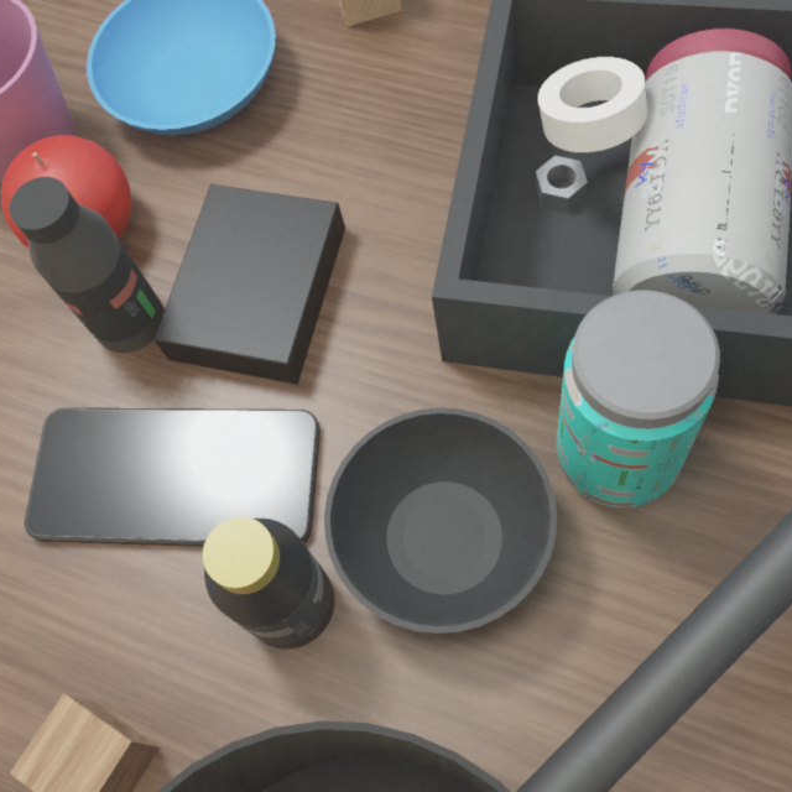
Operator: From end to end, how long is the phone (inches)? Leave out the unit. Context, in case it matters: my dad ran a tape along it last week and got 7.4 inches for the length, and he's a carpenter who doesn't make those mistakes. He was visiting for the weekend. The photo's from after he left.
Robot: 7.4
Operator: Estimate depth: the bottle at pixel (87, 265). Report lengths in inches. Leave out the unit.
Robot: 23.6
